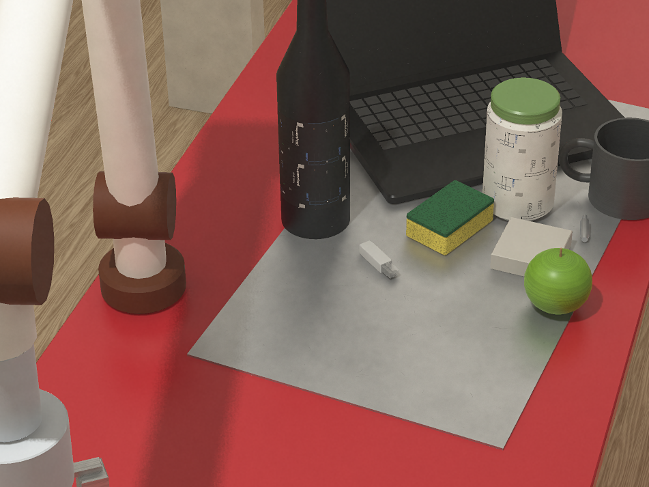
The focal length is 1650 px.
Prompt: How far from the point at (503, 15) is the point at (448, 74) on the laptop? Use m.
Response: 0.1

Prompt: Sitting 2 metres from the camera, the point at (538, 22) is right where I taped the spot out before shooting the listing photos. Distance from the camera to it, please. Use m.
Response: 2

